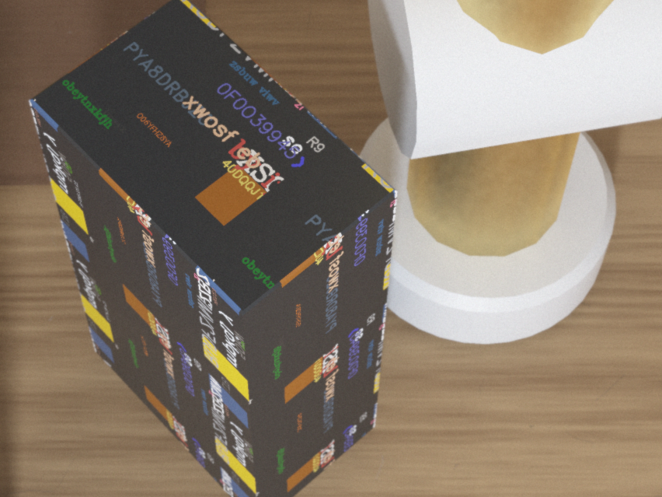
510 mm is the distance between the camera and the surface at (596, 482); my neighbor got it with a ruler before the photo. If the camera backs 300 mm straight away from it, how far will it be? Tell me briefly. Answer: It works out to 810 mm.
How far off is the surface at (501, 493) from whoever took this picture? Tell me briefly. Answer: Seen from the camera, the surface at (501, 493) lies at a depth of 508 mm.
